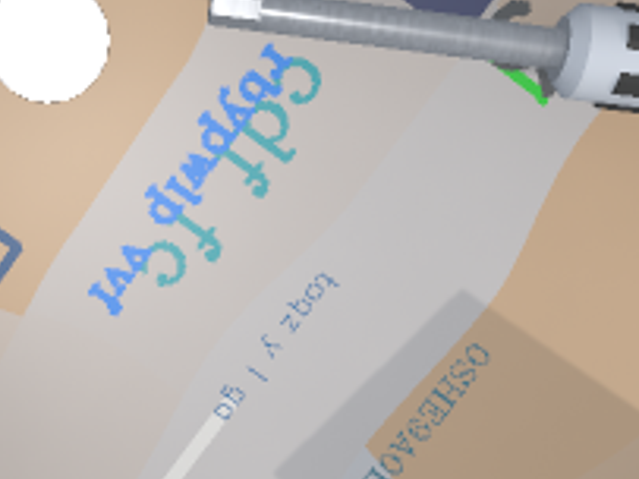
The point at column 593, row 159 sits 28 cm from the camera.
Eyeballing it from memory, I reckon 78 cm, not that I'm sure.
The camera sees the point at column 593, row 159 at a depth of 28 cm.
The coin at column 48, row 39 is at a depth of 25 cm.
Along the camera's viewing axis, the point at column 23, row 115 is 26 cm out.
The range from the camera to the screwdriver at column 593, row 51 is 25 cm.
